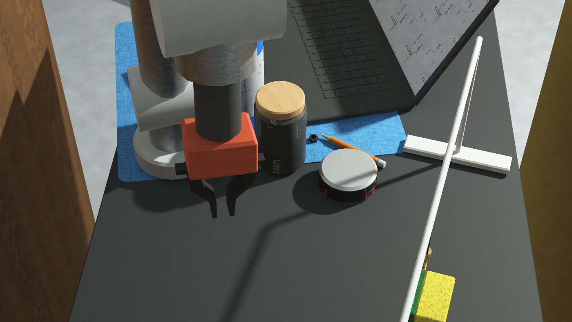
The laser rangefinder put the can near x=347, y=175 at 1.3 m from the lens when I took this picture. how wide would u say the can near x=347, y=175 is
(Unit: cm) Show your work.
Depth ≈ 130.0 cm (from the question)
Opposite edges: (318, 174), (376, 177)
Size in the image = √((376 − 318)² + (177 − 174)²) = 58 px
Focal length ≈ 890 px
Physical size = depth × size in the image ÷ focal length = 130.0 × 58 ÷ 890 = 8.5 cm
